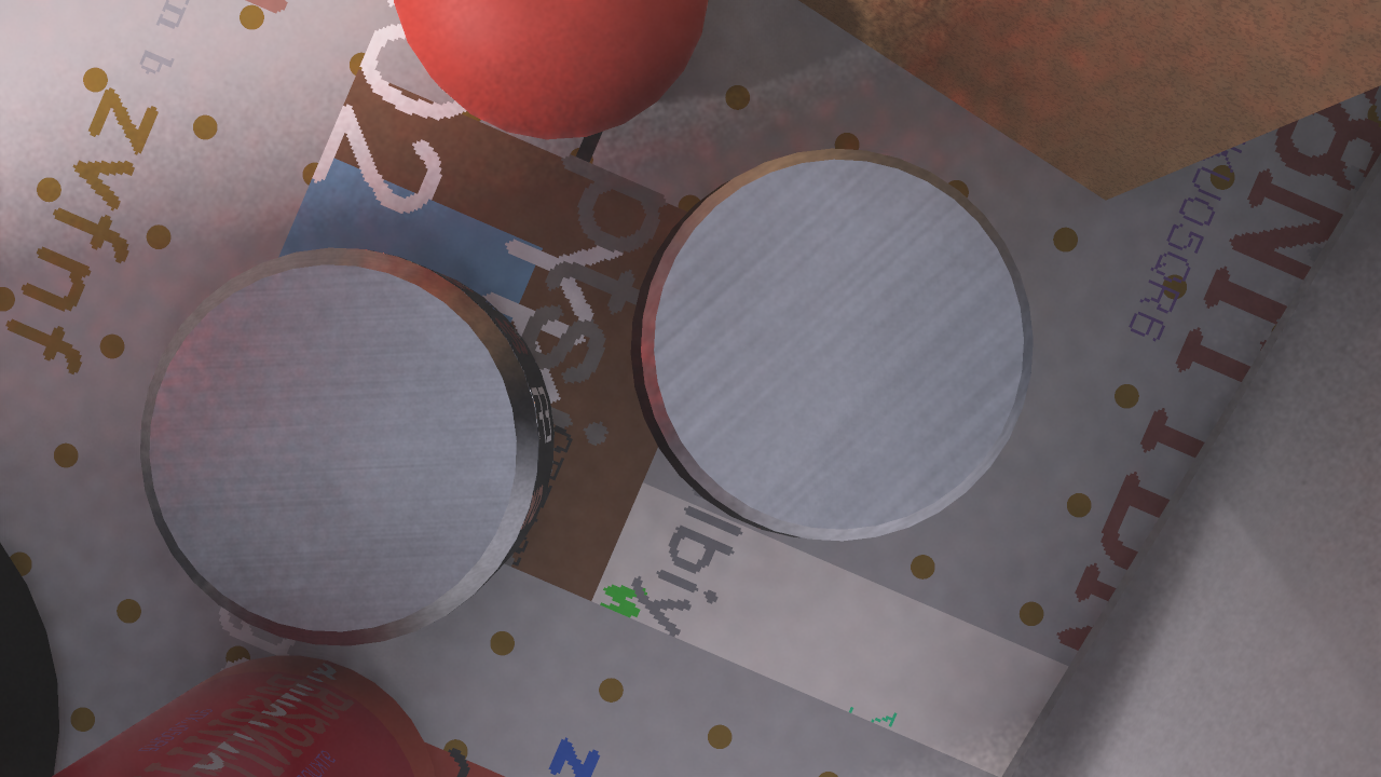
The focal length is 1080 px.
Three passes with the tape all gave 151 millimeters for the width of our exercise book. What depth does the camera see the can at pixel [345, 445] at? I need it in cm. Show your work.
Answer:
True size ≈ 8.5 cm
Edge pixels: (155, 370), (531, 525)
Size in pixels = √((531 - 155)² + (525 - 370)²) = 407 px
Depth = focal length × true size / size in pixels = 1080 × 8.5 / 407 = 22.6 cm
